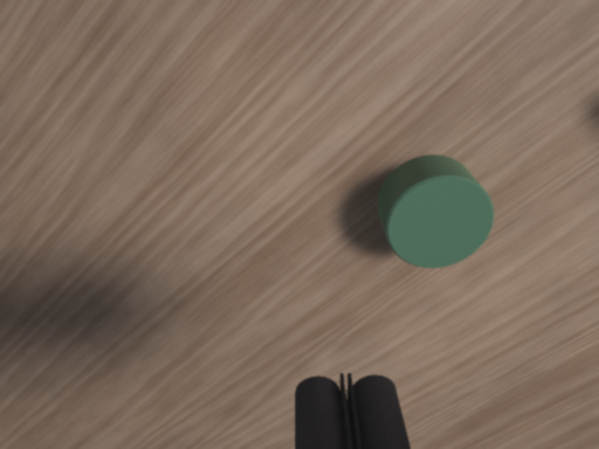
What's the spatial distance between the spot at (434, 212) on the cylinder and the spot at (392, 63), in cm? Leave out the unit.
6.7

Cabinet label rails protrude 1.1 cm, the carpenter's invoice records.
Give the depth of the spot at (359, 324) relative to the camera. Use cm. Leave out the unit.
27

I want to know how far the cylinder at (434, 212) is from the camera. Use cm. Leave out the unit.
20.2

